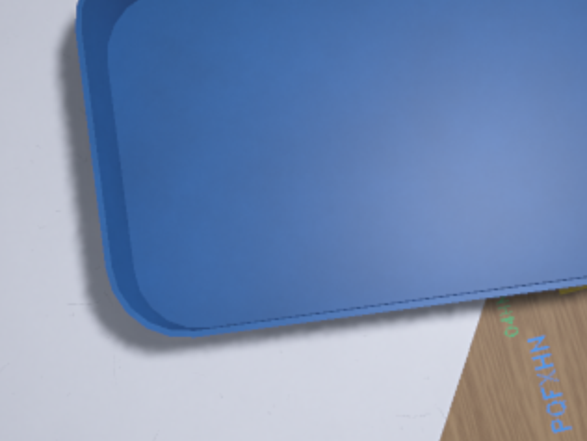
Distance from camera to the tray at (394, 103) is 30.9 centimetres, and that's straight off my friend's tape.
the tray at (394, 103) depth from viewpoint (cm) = 30.9
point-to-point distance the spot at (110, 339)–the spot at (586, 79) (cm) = 24.7
